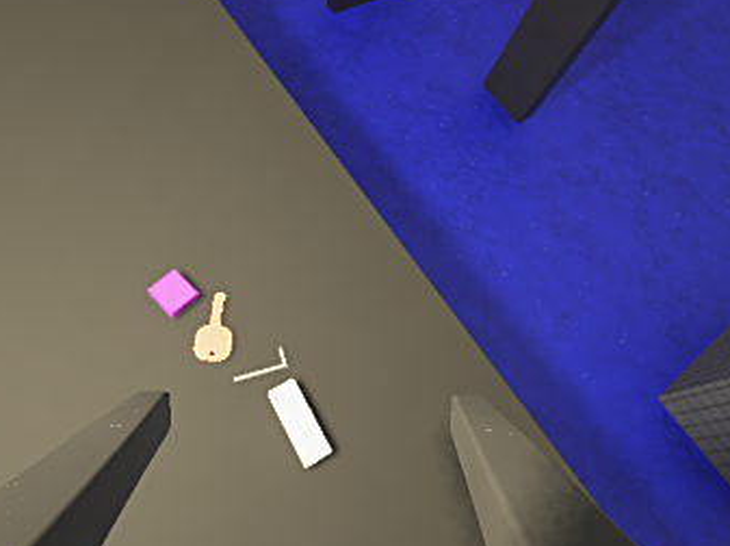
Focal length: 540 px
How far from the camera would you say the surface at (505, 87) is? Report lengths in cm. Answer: The surface at (505, 87) sits about 172.5 cm away.
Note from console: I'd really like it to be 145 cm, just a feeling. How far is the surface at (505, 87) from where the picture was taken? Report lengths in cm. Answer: 172.5 cm, roughly.
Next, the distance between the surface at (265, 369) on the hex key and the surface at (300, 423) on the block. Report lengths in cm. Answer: 5 cm
